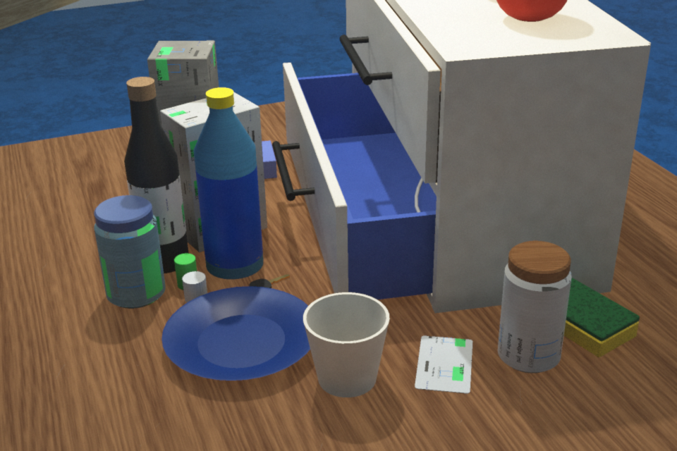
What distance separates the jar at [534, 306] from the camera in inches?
34
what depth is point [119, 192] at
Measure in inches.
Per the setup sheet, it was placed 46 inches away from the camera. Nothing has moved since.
46
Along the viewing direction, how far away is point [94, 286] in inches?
39
